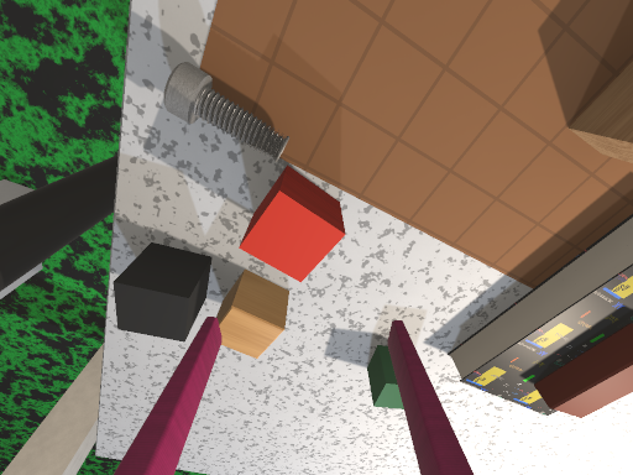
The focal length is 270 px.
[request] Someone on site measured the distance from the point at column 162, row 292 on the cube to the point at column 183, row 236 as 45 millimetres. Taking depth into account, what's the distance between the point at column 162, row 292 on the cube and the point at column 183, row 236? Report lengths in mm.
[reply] 45
